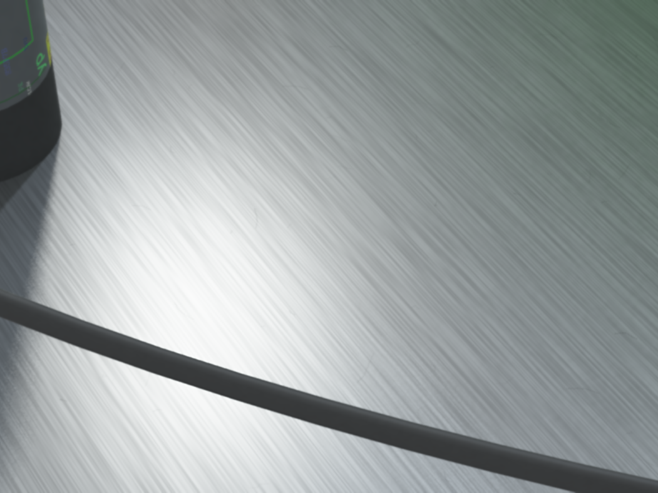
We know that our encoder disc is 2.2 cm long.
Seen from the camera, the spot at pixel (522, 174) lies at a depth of 81 cm.
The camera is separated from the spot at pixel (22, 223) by 80 cm.
